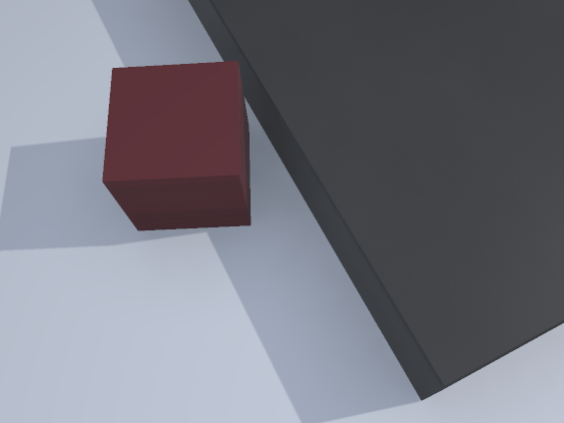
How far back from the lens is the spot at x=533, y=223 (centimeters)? Maybe 19.2 centimetres.
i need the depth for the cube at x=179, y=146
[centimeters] The camera is 19.9 centimetres from the cube at x=179, y=146.
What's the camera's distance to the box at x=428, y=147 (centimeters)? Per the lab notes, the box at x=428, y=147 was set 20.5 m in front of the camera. I think there's been a mix-up: it looks like 20.5 centimetres, not 20.5 m.
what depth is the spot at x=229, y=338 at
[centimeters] It's about 21.8 centimetres away.
